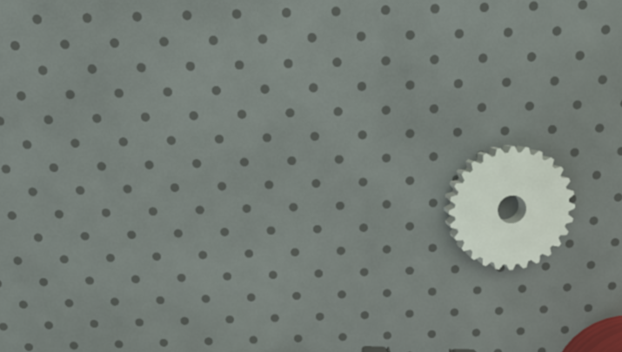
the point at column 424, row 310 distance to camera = 219 mm.
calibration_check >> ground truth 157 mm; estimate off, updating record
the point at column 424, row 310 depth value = 157 mm.
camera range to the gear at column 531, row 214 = 147 mm.
